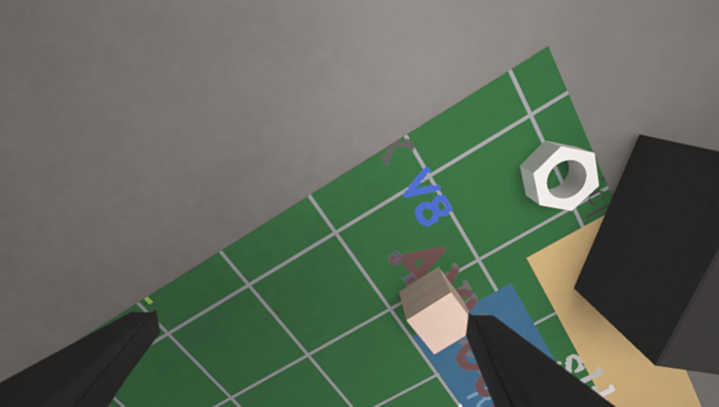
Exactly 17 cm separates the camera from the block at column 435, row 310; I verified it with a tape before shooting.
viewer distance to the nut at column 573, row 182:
17.1 cm
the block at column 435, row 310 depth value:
17 cm
